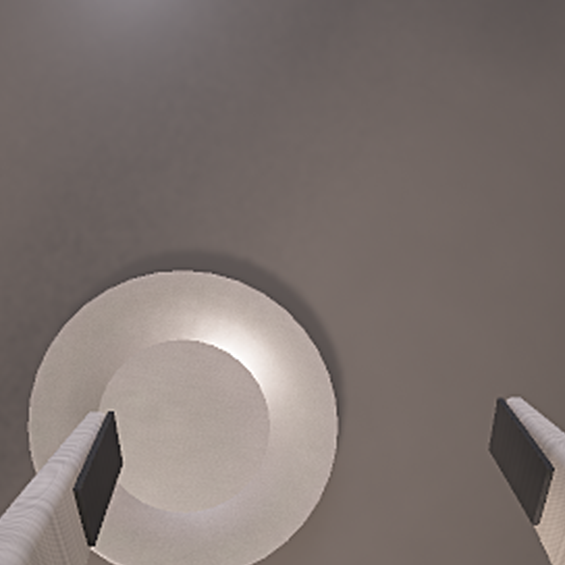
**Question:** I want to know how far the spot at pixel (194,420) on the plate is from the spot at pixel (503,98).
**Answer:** 0.37 metres

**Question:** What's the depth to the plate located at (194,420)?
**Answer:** 0.353 metres

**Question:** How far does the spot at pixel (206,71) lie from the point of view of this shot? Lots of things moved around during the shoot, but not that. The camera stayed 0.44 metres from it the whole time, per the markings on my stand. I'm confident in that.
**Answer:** 0.44 metres

